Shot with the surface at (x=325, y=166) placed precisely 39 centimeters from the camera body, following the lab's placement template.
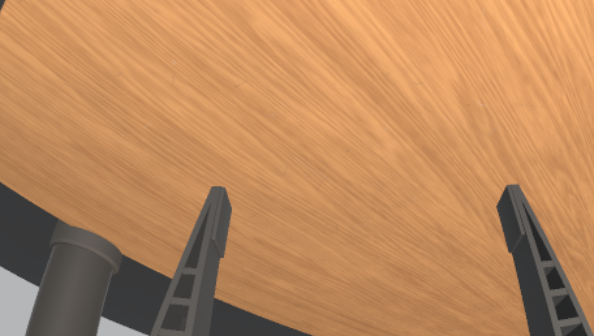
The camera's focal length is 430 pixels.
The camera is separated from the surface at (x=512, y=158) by 36 centimeters.
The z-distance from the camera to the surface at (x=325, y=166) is 39 centimeters.
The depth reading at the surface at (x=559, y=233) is 47 centimeters.
